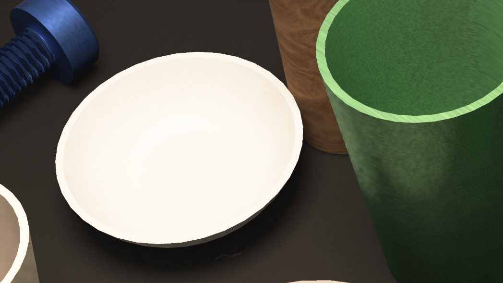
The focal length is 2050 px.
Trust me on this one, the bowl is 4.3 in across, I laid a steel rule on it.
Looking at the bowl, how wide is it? The physical width of the bowl comes out to 4.3 in.
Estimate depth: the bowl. The distance from the camera to the bowl is 36.4 in.
